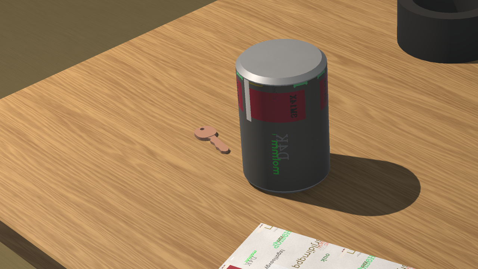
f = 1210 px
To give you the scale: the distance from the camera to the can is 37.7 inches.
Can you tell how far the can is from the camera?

37.7 inches

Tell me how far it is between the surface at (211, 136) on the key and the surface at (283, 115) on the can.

5.4 inches

